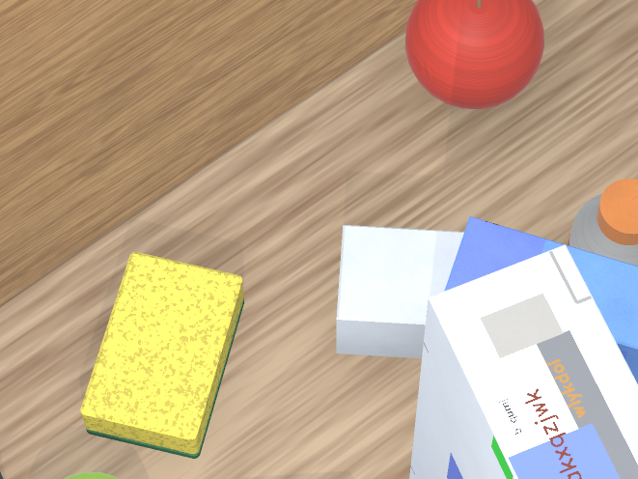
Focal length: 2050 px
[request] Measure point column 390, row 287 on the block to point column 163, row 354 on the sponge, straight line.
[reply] Close to 12 cm.
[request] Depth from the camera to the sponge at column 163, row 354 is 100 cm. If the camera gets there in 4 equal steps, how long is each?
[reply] That would be 25 cm.
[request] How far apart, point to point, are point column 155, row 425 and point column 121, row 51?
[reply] I get 65.7 cm.
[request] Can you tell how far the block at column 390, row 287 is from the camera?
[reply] It's 99.8 cm away.
